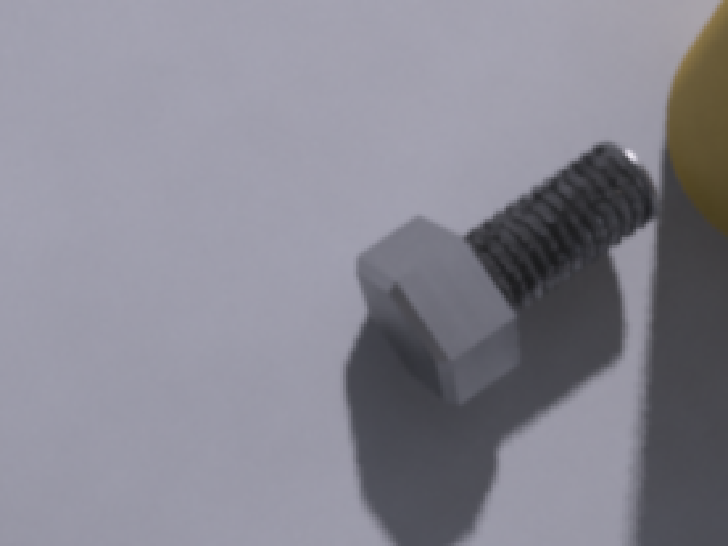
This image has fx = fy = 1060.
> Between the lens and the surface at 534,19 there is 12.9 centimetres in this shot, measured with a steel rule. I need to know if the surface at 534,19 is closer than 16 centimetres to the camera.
yes
